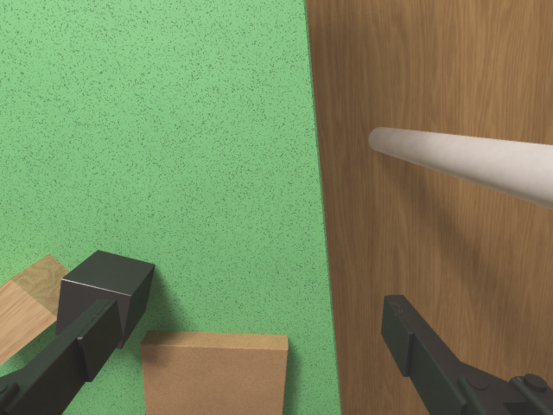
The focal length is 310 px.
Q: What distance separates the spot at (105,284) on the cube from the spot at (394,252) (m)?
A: 1.262
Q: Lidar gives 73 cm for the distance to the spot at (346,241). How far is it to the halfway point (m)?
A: 0.365
